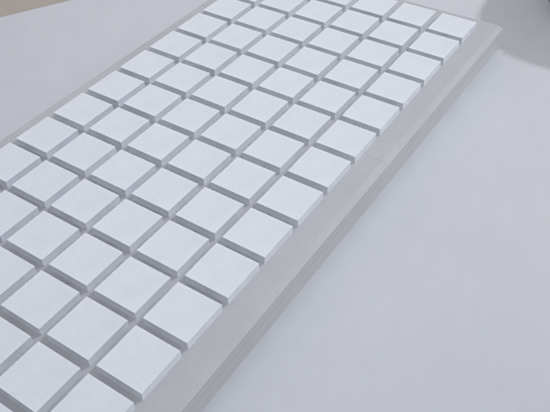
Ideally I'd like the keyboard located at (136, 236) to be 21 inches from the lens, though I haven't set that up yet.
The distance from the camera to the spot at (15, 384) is 7.8 inches.
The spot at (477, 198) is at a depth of 10.8 inches.
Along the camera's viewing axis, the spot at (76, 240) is 9.5 inches out.
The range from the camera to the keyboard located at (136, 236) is 9.4 inches.
